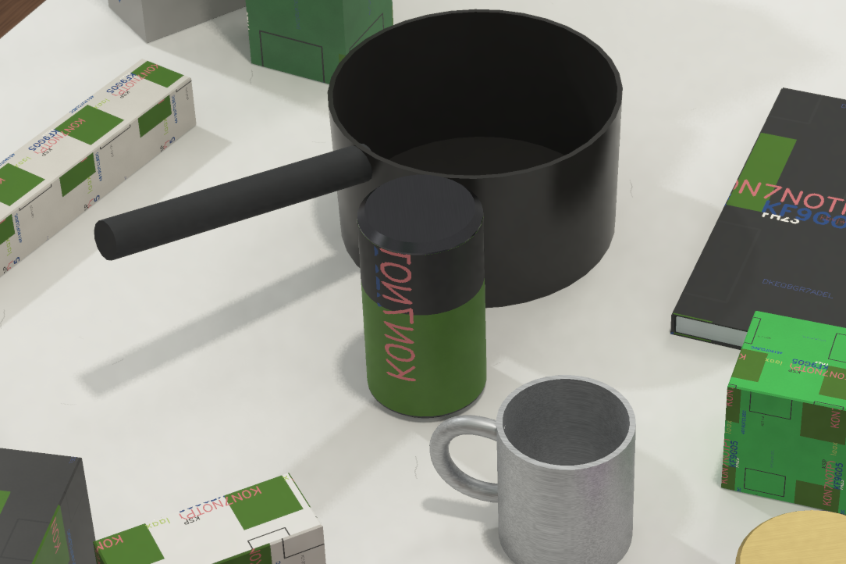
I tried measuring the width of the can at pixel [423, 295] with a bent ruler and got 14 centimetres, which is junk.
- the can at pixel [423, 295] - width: 6.5 centimetres
